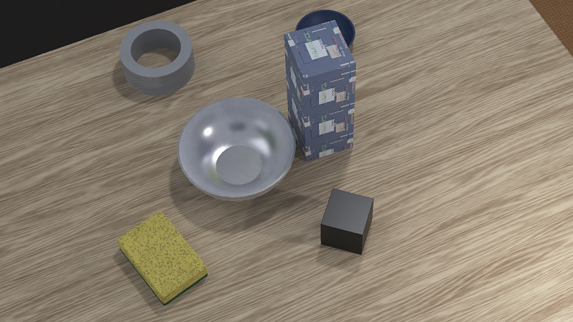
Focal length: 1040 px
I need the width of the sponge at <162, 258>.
Approx. 0.07 m

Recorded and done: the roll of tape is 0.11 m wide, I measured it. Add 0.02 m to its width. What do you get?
0.13 m

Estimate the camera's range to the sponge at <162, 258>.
Approx. 1.42 m

